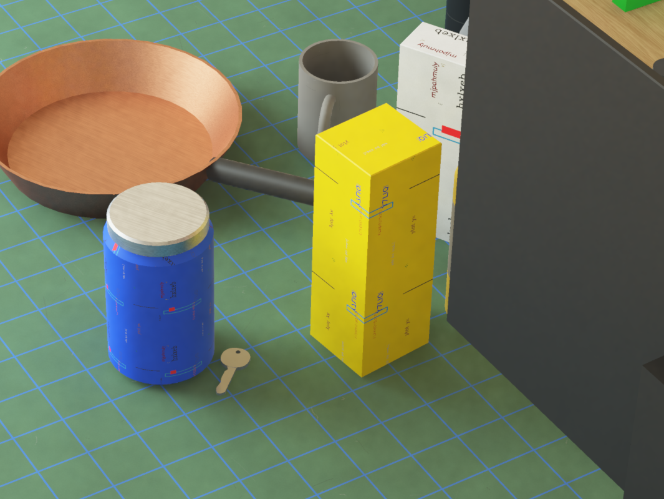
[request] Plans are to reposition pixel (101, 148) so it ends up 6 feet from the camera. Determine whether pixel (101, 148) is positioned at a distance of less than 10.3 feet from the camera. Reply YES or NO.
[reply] YES
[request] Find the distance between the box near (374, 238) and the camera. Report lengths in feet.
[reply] roughly 6.1 feet
